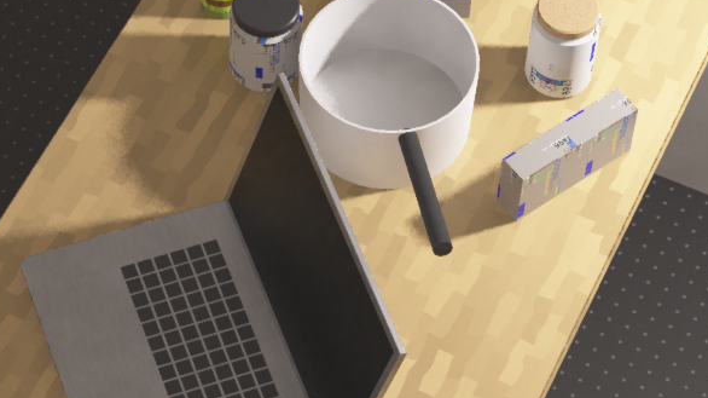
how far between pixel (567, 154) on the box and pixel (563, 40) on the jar Approx. 0.14 m
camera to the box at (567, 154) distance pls Approx. 3.03 m
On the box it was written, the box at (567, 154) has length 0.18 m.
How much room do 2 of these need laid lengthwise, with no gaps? 0.36 m
